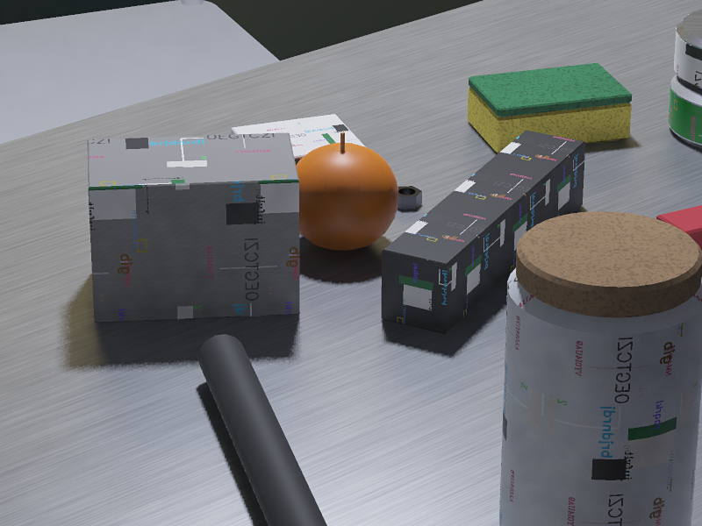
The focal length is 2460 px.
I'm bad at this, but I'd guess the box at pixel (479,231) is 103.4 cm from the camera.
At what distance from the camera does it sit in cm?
136.1
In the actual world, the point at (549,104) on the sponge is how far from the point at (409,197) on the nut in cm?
13.2
